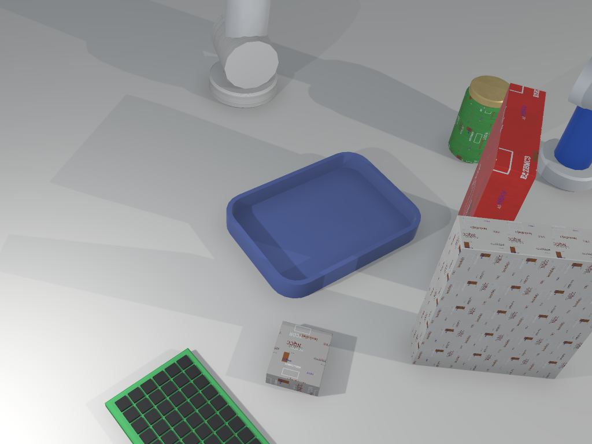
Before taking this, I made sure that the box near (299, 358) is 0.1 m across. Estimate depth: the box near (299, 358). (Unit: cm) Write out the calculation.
Physical span = 10.0 cm (your figure)
Endpoints: (272, 351), (325, 365)
Apparent span = √((325 - 272)² + (365 - 351)²) = 55 px
Focal length ≈ 640 px
Depth = focal length × physical span / apparent span = 640 × 10.0 / 55 = 116.4 cm
